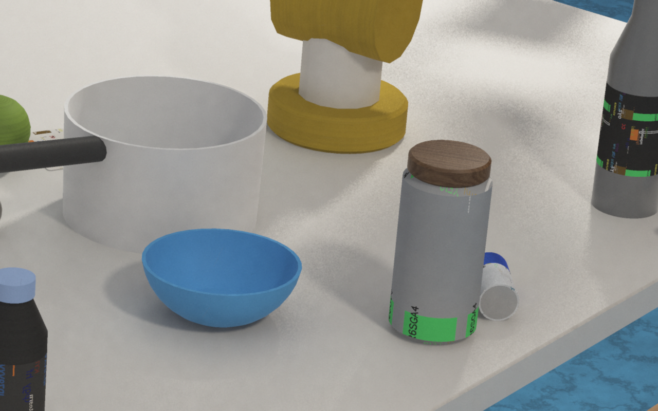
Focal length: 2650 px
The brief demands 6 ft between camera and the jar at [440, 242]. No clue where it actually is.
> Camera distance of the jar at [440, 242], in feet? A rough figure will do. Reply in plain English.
Estimated at 7 ft.
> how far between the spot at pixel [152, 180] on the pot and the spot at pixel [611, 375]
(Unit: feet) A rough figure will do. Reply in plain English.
~7 ft
